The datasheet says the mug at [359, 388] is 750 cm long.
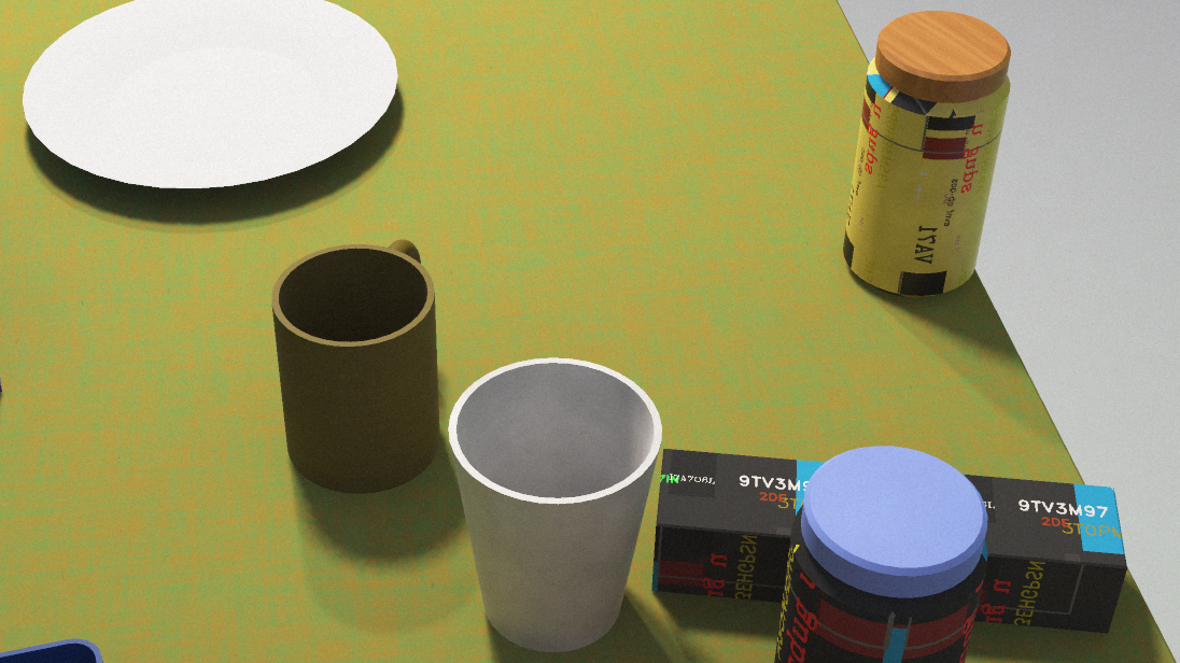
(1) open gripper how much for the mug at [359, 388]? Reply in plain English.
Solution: I'd put it at 6.8 cm.
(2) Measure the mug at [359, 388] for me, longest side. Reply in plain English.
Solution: It looks closer to 11 cm, so I'd double-check that 750 cm.
